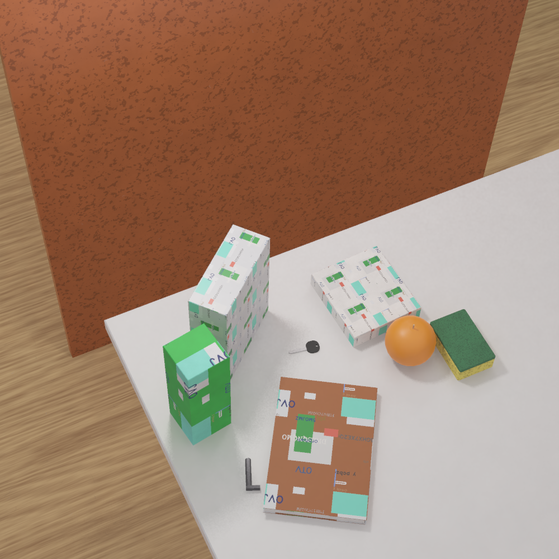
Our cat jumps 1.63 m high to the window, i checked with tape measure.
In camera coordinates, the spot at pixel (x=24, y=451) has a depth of 2.52 m.
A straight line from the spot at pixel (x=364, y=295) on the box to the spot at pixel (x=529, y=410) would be 0.32 m long.
